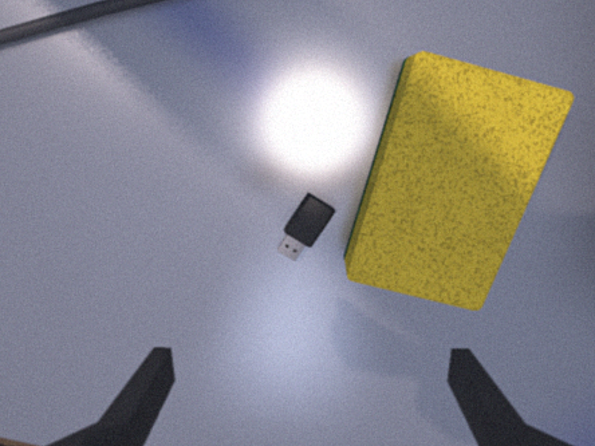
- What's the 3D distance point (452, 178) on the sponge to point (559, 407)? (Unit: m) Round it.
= 0.19
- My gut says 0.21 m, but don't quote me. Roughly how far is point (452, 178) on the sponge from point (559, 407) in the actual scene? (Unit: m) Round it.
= 0.19
